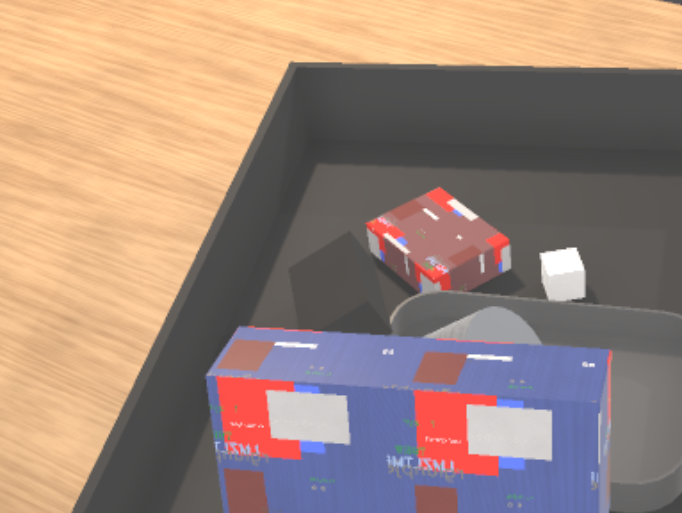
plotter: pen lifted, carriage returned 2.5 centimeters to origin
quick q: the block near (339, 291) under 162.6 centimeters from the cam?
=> Yes.
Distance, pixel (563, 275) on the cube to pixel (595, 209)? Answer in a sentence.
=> The distance from pixel (563, 275) on the cube to pixel (595, 209) is 11.4 centimeters.
